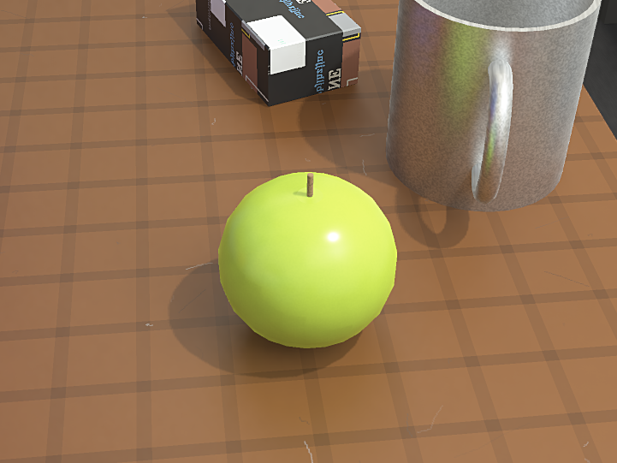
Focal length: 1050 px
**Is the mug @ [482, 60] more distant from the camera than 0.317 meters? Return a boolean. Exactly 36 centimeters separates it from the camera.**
True

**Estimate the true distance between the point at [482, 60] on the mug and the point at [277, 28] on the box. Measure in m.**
Approx. 0.116 meters

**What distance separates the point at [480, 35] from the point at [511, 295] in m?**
Approx. 0.09 meters

